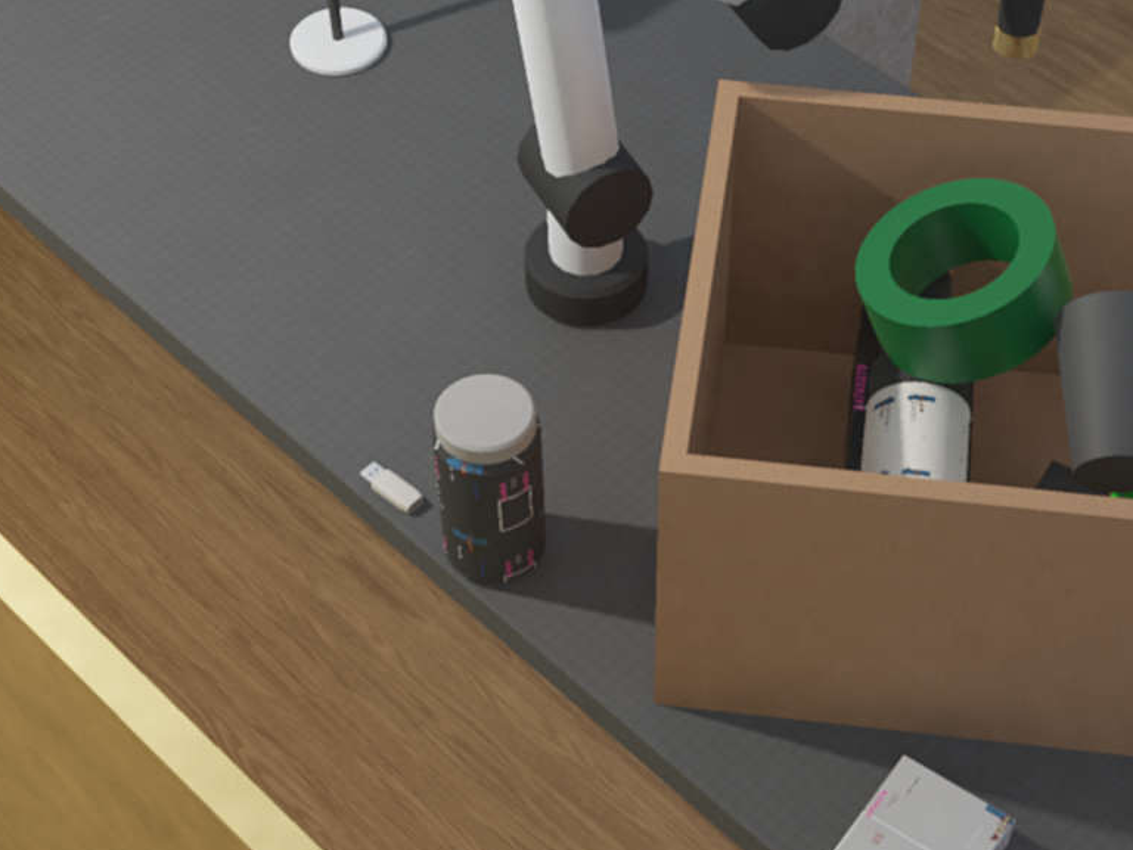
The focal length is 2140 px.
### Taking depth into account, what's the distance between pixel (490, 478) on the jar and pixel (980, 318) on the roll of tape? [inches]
11.5 in

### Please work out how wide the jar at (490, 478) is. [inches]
2.4 in

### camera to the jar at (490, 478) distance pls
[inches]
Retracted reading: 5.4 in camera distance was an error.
48.4 in

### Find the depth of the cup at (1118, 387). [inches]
45.3 in

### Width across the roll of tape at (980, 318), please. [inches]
4.4 in

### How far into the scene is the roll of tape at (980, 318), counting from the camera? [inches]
46.3 in

